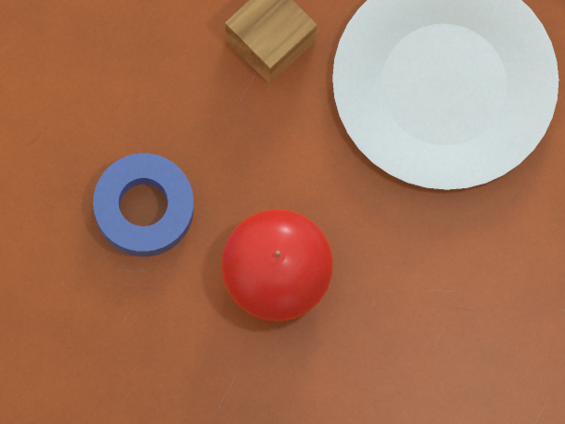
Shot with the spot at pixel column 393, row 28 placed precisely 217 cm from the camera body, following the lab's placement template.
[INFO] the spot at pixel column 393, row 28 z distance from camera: 217 cm
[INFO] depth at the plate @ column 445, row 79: 217 cm
